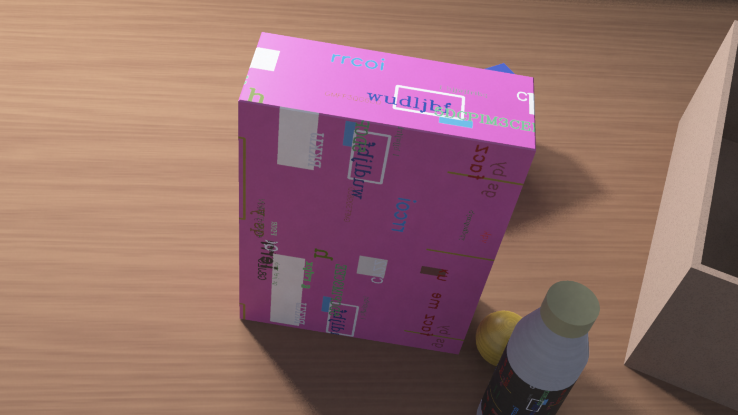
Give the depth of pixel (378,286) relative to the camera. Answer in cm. 53.5 cm
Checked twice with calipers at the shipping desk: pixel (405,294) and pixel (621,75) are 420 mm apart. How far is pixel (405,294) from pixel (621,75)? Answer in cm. 42 cm
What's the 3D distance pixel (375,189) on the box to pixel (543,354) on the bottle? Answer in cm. 13.4 cm
